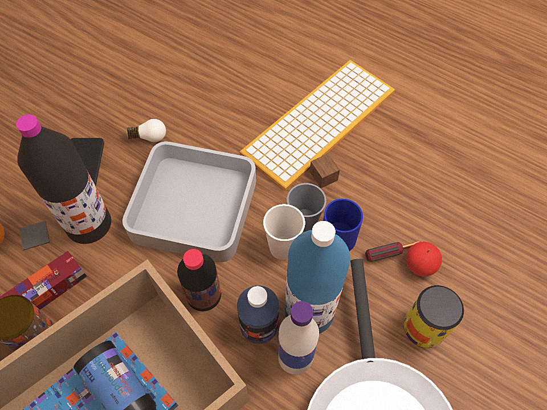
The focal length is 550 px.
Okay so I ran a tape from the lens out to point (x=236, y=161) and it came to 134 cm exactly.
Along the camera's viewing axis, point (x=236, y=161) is 134 cm out.
